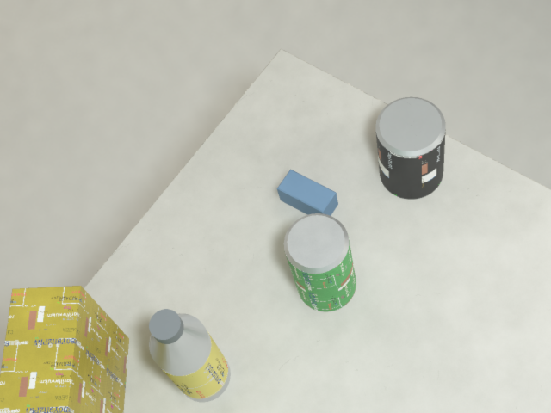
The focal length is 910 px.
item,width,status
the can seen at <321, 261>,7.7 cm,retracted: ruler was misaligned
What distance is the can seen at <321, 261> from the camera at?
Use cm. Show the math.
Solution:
Real size ≈ 6.2 cm
Edge pixels: (291, 270), (351, 255)
Apparent size = sqrt((351 - 291)^2 + (270 - 255)^2) = 62 px
Distance = focal length * real size / apparent size = 910 * 6.2 / 62 = 91.0 cm
